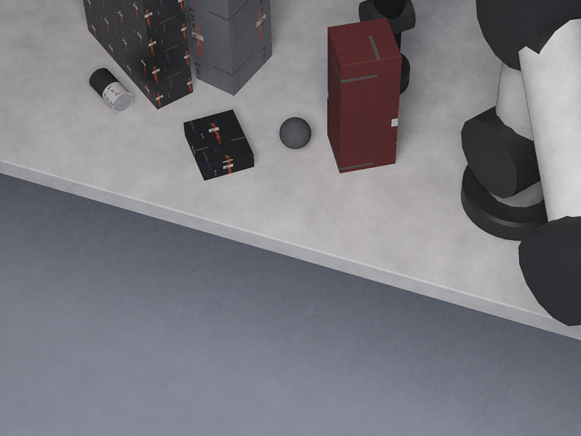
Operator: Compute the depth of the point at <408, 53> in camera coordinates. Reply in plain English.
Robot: The distance between the lens and the point at <408, 53> is 6.3 feet.
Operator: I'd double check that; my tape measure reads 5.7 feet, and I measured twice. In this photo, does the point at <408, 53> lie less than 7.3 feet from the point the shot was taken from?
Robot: Yes.
